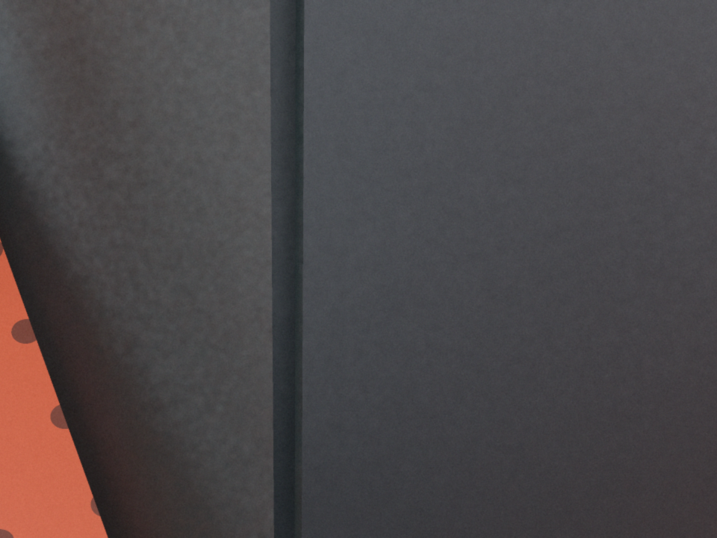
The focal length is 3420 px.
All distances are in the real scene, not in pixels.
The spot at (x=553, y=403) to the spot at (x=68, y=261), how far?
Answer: A string stretched from the spot at (x=553, y=403) to the spot at (x=68, y=261) would measure 18.7 centimetres.
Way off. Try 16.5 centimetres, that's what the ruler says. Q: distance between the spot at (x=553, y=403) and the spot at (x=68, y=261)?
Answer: A string stretched from the spot at (x=553, y=403) to the spot at (x=68, y=261) would measure 16.5 centimetres.
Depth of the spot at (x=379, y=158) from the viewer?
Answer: The spot at (x=379, y=158) sits 41.2 centimetres from the camera.
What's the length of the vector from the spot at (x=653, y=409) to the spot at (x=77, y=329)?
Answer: A string stretched from the spot at (x=653, y=409) to the spot at (x=77, y=329) would measure 17.4 centimetres.
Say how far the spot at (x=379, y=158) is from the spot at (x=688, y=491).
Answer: A straight line from the spot at (x=379, y=158) to the spot at (x=688, y=491) would be 11.4 centimetres long.
